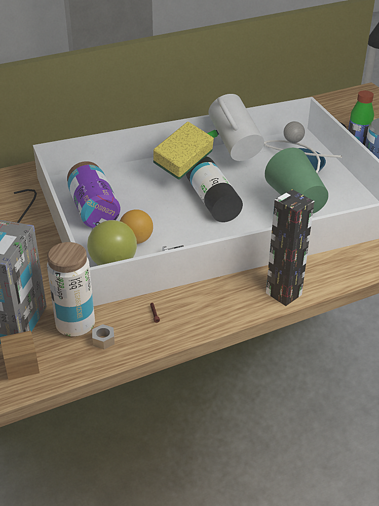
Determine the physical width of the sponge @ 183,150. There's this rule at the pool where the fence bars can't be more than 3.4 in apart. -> 2.8 in
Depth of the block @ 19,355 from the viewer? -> 40.8 in
